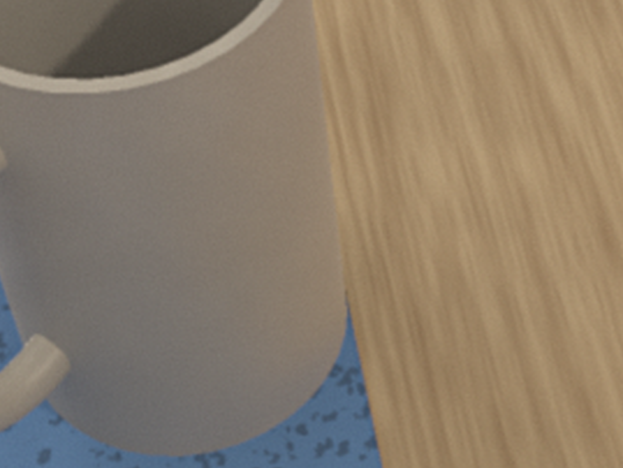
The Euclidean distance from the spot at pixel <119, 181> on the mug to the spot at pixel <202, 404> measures 7.1 centimetres.
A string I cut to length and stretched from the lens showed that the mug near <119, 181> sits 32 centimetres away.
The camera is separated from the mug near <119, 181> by 32 centimetres.
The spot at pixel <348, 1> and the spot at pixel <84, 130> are 15.9 centimetres apart.
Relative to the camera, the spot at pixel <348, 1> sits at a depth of 45.8 centimetres.
